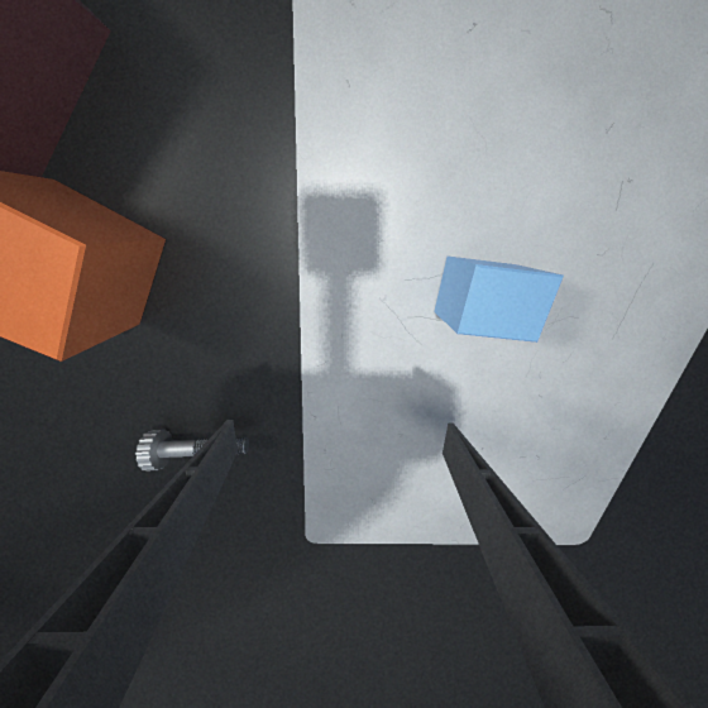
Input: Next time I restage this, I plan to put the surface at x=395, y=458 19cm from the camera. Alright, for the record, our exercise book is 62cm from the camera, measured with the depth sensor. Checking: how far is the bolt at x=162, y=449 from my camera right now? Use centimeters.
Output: 21
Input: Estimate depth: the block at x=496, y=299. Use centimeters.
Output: 14
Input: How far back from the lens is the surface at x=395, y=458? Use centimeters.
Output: 24
